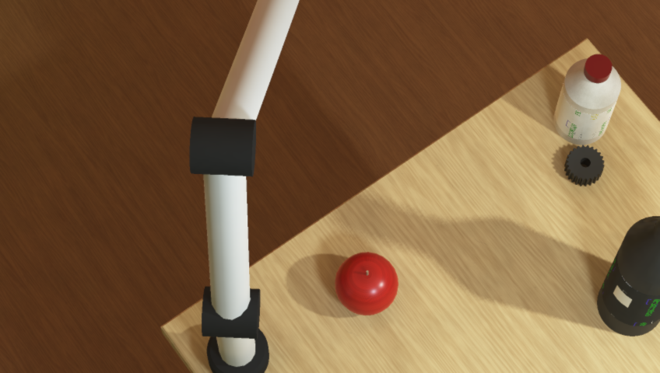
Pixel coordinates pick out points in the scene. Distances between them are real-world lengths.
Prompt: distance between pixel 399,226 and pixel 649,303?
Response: 0.32m.

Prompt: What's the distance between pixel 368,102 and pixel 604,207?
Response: 1.01m.

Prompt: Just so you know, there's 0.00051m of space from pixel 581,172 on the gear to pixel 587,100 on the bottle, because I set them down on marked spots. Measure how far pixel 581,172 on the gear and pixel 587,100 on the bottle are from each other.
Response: Roughly 0.1m. The 0.00051m figure must have the wrong number or unit.

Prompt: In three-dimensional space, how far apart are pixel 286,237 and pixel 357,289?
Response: 0.98m.

